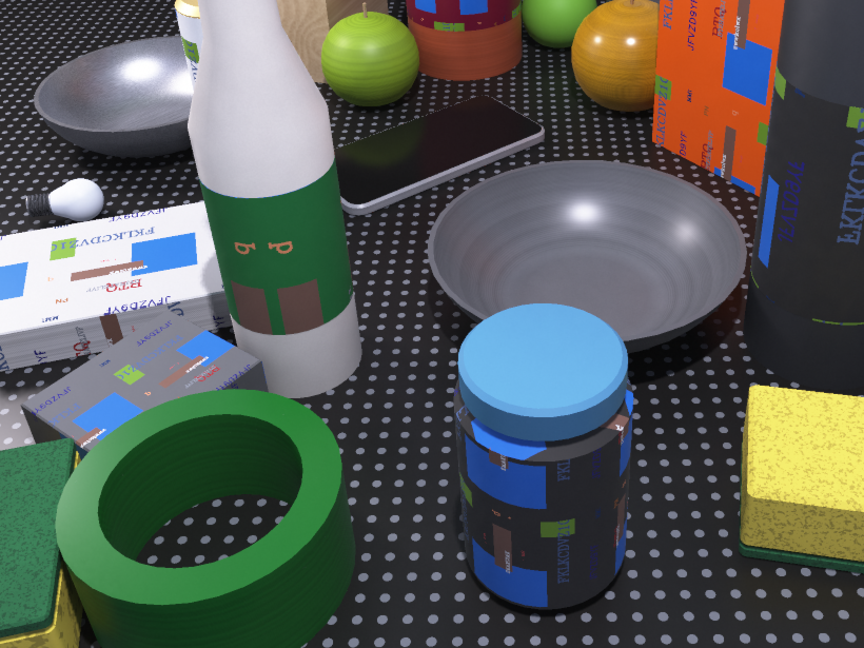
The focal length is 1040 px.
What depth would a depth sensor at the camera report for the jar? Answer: Approximately 34.8 cm.
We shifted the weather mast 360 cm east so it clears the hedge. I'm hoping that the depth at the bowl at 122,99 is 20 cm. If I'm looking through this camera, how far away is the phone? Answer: I'd say 67.9 cm.
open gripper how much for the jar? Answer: 6.1 cm wide.
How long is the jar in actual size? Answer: Probably 11.5 cm.
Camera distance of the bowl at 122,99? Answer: Roughly 75.4 cm from the viewpoint.
